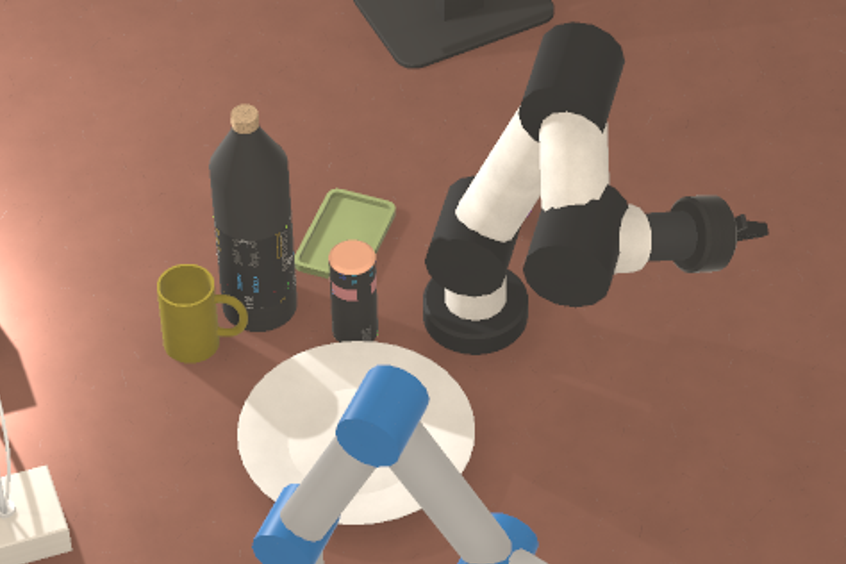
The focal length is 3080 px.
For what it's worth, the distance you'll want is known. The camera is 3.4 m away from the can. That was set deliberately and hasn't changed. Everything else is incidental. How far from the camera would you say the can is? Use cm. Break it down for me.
Depth = 340.0 cm (from the question)
There's nothing to calculate: the depth is 340.0 cm.
